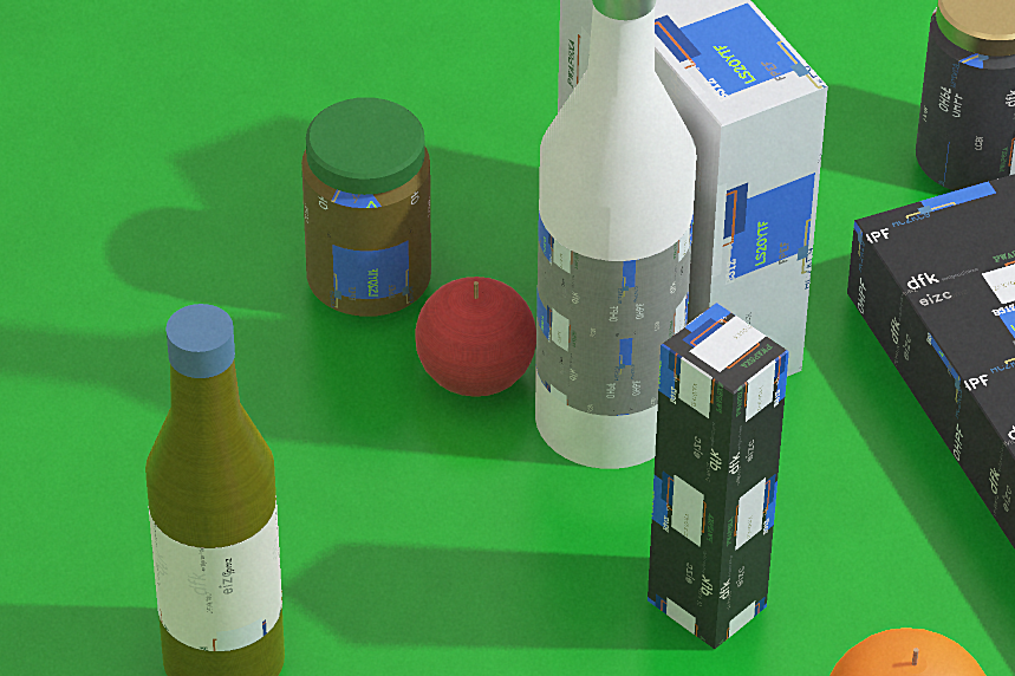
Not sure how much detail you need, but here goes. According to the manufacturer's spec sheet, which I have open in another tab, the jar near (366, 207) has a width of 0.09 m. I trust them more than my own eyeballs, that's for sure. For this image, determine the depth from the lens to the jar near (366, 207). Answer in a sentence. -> The distance from the camera to the jar near (366, 207) is 2.76 m.
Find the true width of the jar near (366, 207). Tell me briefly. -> The true width of the jar near (366, 207) is 0.09 m.
